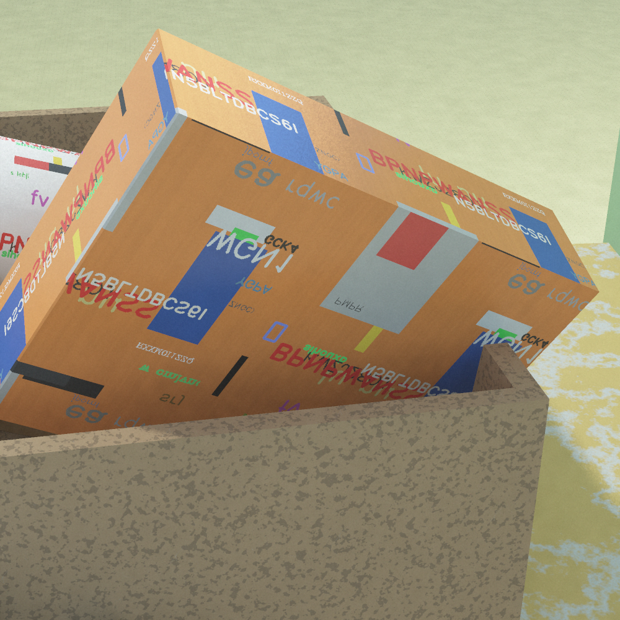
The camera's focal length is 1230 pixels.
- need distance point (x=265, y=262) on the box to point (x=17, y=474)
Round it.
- ~12 centimeters
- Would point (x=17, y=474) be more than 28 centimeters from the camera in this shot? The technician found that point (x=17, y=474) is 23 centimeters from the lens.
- no
